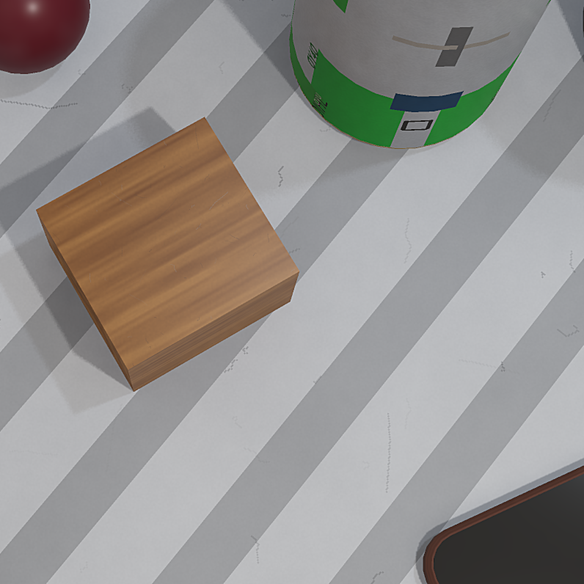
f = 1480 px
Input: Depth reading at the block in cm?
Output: Roughly 39.4 cm.
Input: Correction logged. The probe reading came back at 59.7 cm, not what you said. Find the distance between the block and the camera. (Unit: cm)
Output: 59.7 cm.
